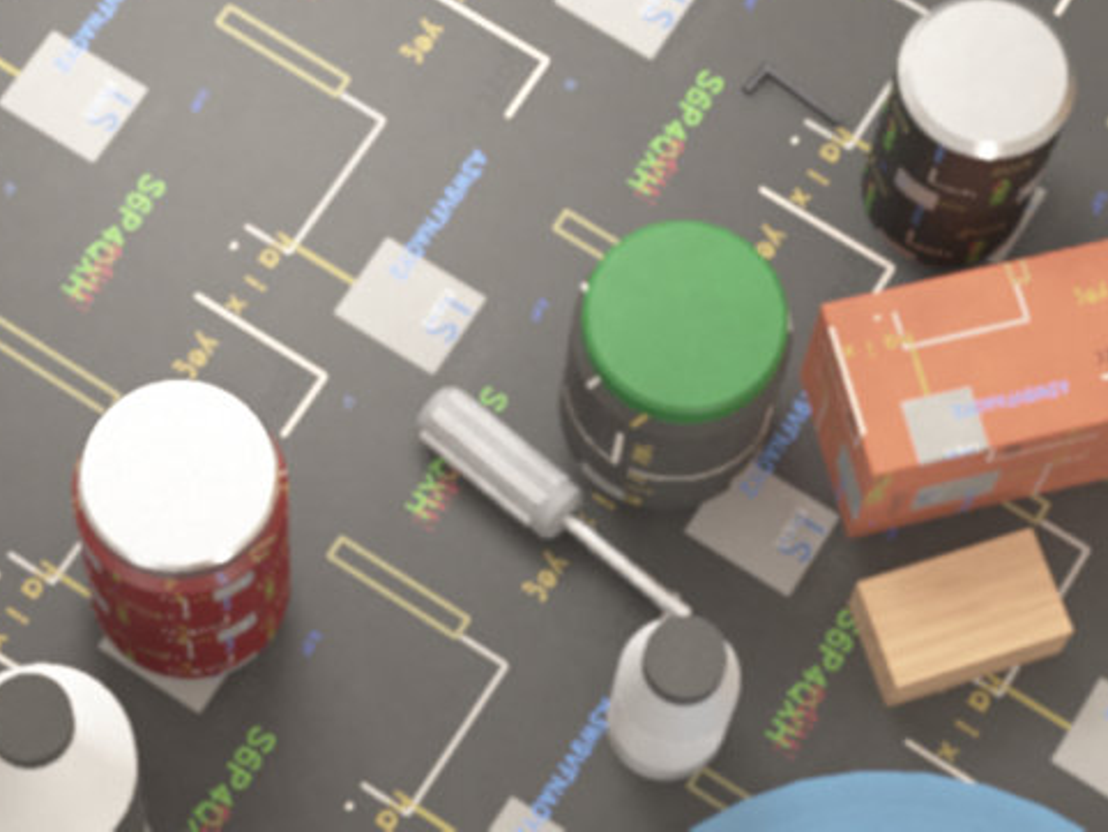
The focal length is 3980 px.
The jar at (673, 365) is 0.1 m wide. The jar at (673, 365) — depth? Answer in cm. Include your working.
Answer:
Real size = 10.0 cm (as stated)
Endpoints: (567, 343), (779, 385)
Apparent size = √((779 − 567)² + (385 − 343)²) = 216 px
Depth = focal length × real size ÷ apparent size = 3980 × 10.0 ÷ 216 = 184.3 cm
